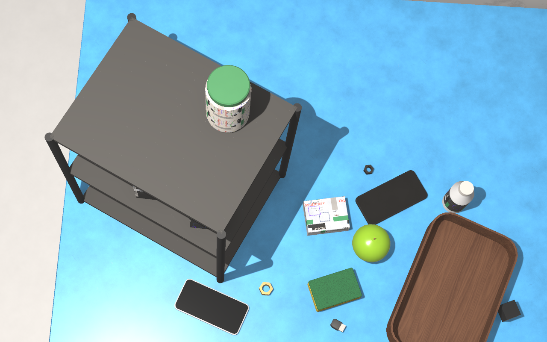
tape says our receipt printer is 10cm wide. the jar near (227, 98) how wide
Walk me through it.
Distance from the camera ≈ 154.9 cm
Edge pixels: (205, 98), (250, 98)
Size in the image = 250 - 205 = 45 px
Focal length ≈ 930 px
Real size = distance from the camera × size in the image / focal length = 154.9 × 45 / 930 = 7.5 cm
